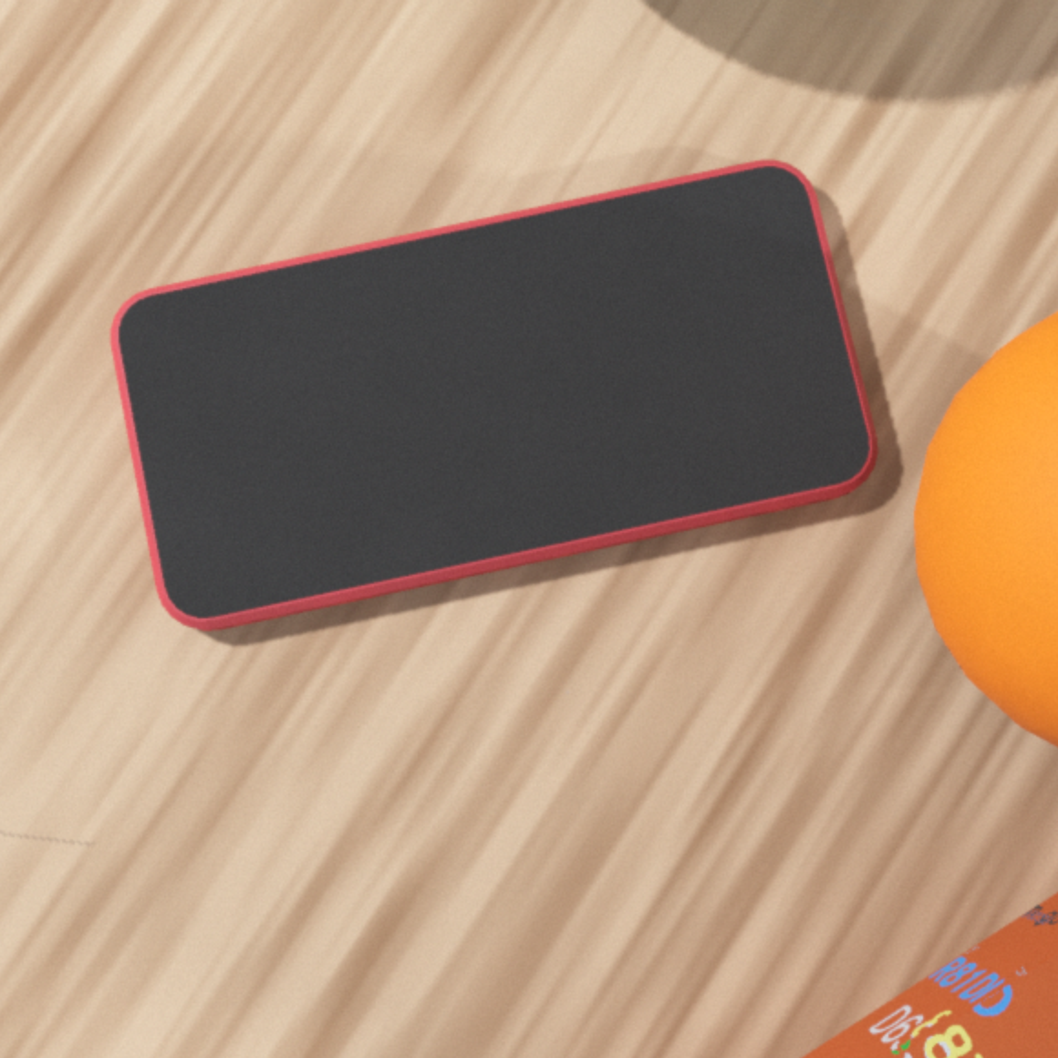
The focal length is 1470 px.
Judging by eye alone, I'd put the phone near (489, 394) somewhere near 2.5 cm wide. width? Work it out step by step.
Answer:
Distance ≈ 28.6 cm
Opposite edges: (456, 225), (527, 563)
Size in pixels = √((527 - 456)² + (563 - 225)²) = 345 px
True size = distance × size in pixels / focal length = 28.6 × 345 / 1470 = 6.7 cm
